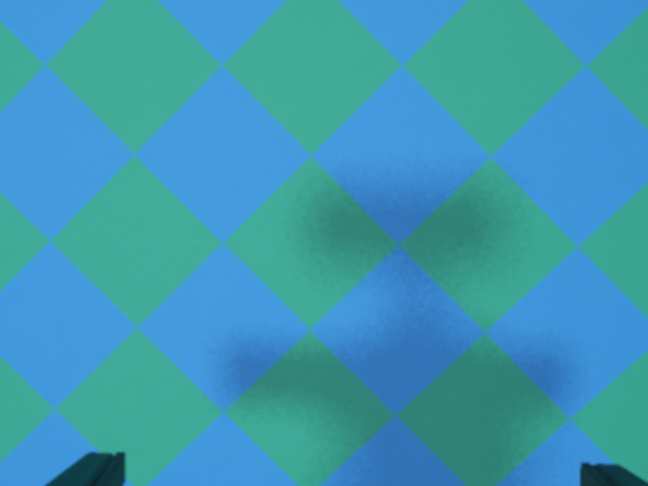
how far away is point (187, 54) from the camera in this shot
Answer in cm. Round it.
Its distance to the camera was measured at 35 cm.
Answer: 35
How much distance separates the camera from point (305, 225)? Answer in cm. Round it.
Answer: 37
